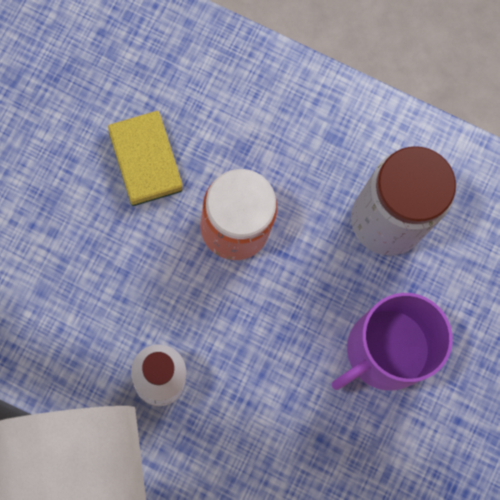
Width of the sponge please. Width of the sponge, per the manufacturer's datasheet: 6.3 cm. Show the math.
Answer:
Real size ~ 6.3 cm (from the question)
There's nothing to calculate: the width is 6.3 cm.
